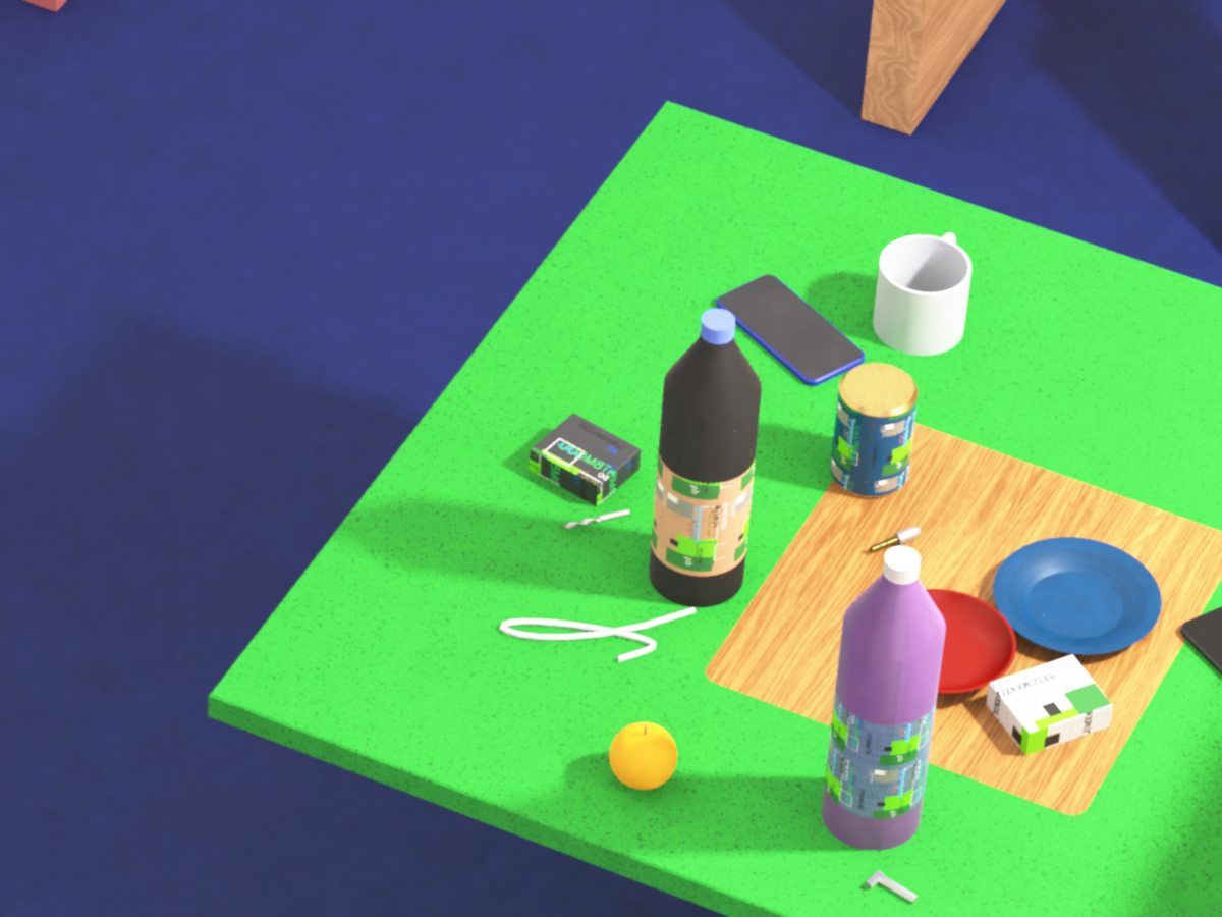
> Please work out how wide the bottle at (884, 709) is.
9 cm
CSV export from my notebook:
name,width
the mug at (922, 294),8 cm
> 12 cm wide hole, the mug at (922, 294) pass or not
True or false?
True
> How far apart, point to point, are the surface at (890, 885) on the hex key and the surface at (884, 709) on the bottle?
16 cm
